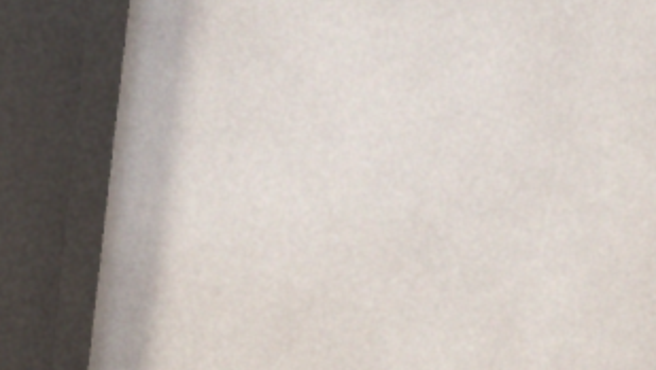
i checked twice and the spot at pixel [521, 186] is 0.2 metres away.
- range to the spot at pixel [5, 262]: 0.19 metres
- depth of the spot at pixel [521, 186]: 0.2 metres
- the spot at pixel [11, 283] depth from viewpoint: 0.19 metres
